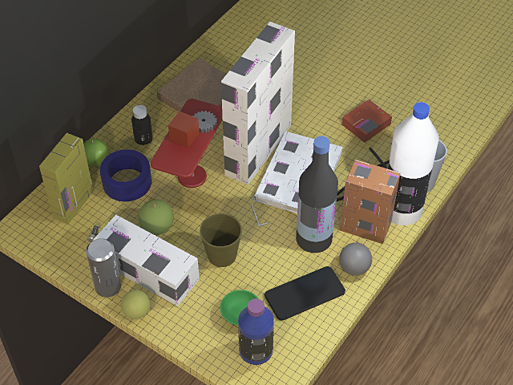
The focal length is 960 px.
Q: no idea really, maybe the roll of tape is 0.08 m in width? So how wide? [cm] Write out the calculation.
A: Depth ≈ 205.4 cm
Edge pixels: (101, 179), (150, 171)
Size in pixels = √((150 − 101)² + (179 − 171)²) = 50 px
Physical size = depth × size in pixels / focal length = 205.4 × 50 / 960 = 10.7 cm
